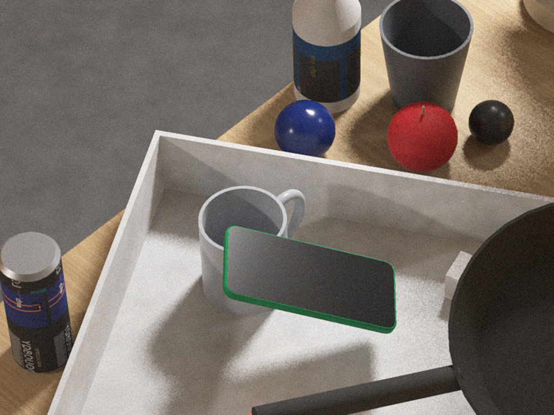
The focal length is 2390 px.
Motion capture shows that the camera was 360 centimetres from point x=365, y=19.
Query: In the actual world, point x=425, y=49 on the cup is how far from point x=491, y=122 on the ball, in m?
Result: 0.12 metres
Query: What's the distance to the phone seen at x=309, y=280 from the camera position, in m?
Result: 2.02 metres
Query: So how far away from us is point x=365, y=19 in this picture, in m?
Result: 3.6 metres
